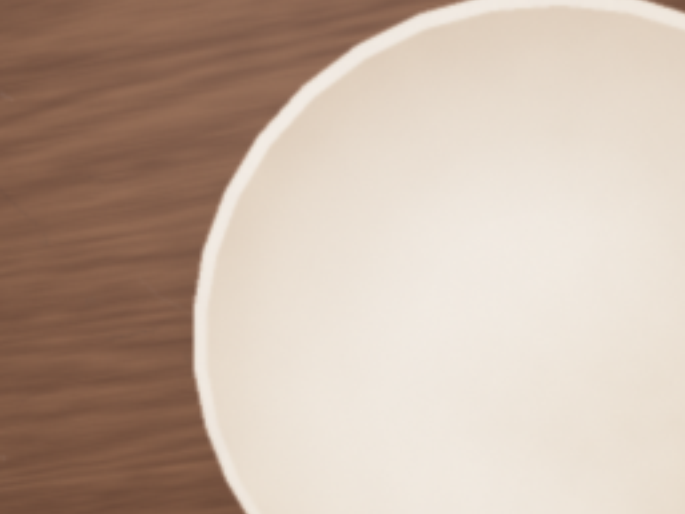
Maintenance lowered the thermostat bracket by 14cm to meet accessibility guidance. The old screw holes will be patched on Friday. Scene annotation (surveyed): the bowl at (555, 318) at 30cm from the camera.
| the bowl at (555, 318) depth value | 30cm |
